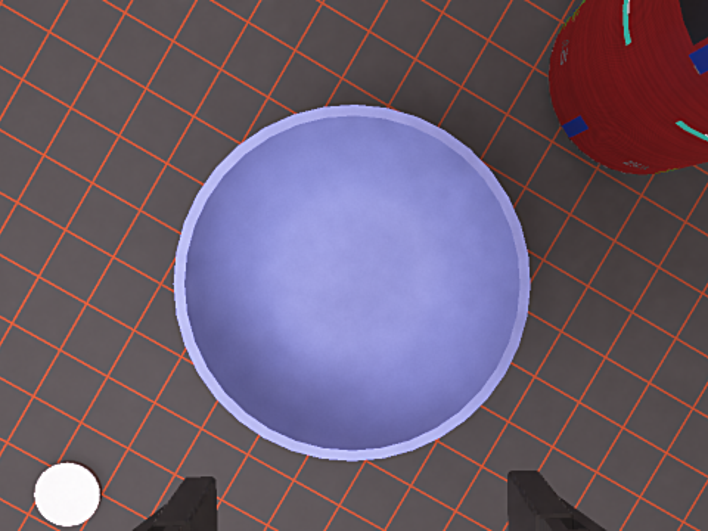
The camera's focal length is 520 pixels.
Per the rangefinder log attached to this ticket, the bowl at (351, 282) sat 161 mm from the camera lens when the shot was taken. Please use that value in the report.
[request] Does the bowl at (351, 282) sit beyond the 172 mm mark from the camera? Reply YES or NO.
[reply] NO
